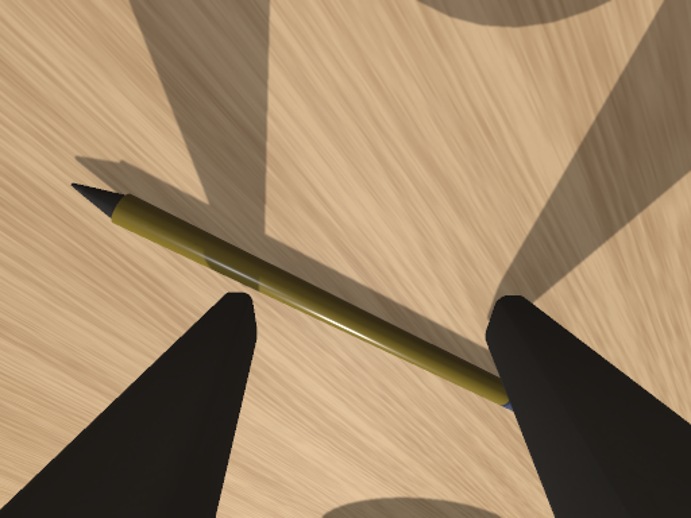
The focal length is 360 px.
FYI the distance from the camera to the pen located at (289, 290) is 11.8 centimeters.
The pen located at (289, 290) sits 11.8 centimeters from the camera.
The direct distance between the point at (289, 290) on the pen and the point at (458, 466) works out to 15.5 centimeters.
